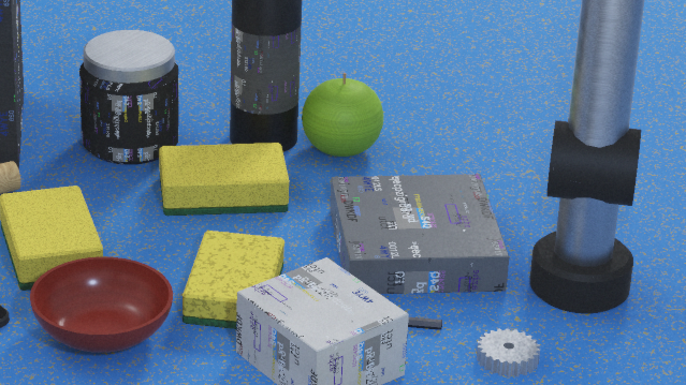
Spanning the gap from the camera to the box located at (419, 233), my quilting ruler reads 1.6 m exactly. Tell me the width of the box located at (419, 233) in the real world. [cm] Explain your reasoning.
Distance = 160.0 cm, as given
Edge pixels: (336, 235), (500, 232)
Size in pixels = √((500 − 336)² + (235 − 232)²) = 164 px
Focal length ≈ 2040 px
Real size = distance × size in pixels / focal length = 160.0 × 164 / 2040 = 12.9 cm
